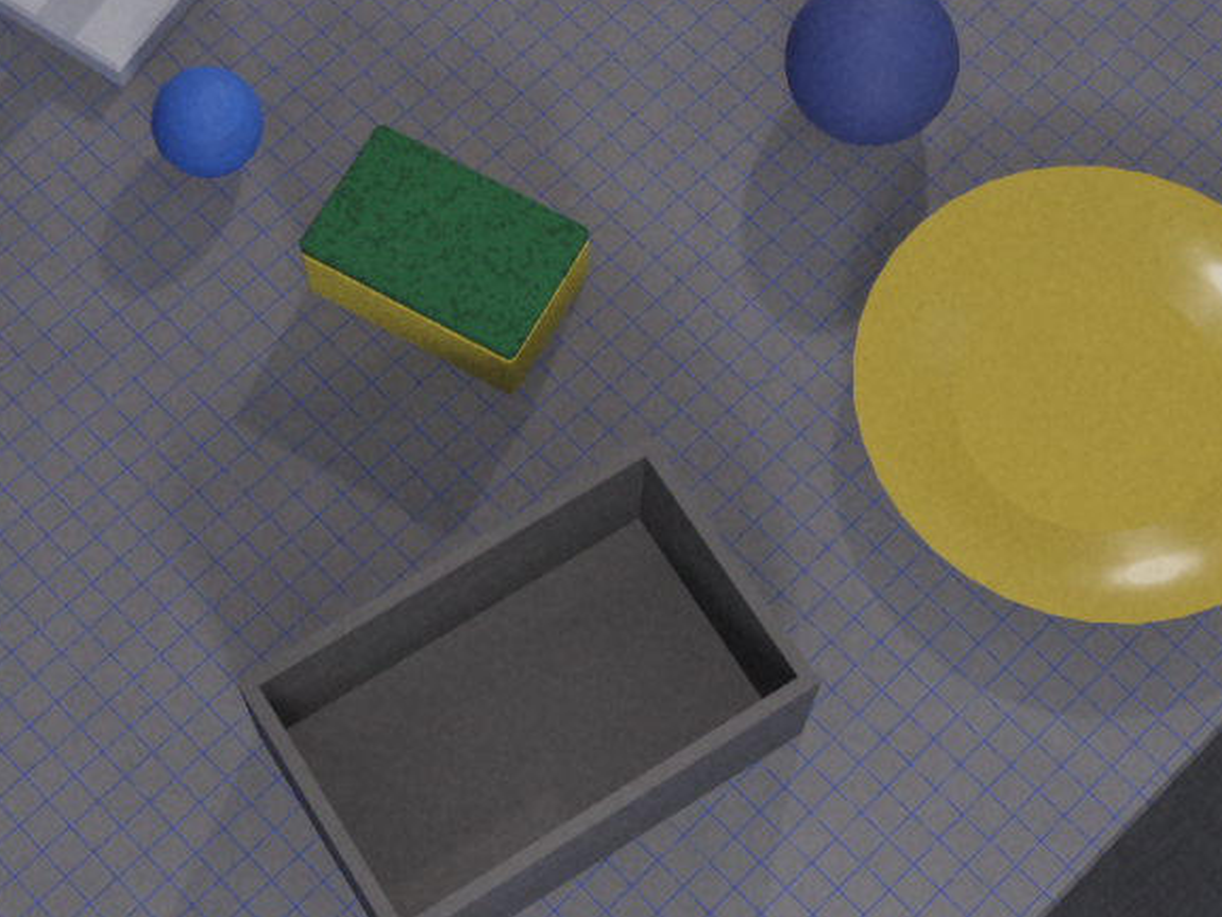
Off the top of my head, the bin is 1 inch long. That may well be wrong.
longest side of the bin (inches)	7
